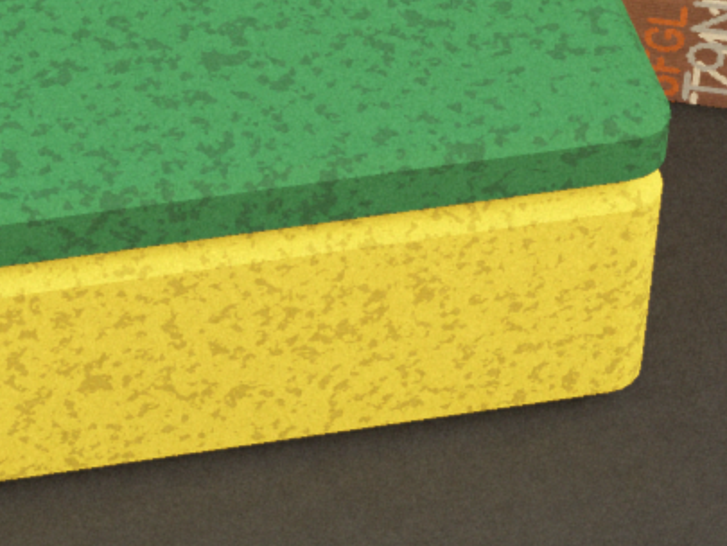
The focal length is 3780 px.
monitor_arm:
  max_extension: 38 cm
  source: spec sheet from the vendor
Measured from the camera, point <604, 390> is 29 cm away.
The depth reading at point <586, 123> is 27.2 cm.
